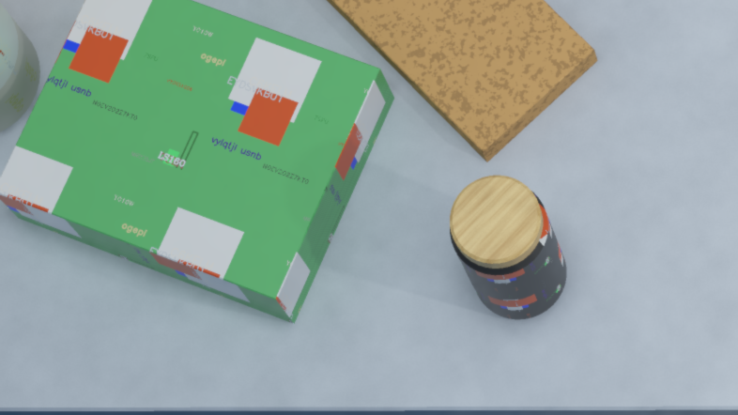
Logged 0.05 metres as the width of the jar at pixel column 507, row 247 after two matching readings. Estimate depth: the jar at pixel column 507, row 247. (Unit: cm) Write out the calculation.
True span ≈ 5.0 cm (from the question)
Edge pixels: (462, 265), (552, 229)
Span in pixels = sqrt((552 - 462)^2 + (265 - 229)^2) = 97 px
Focal length ≈ 3150 px
Depth = focal length * true span / span in pixels = 3150 * 5.0 / 97 = 162.4 cm
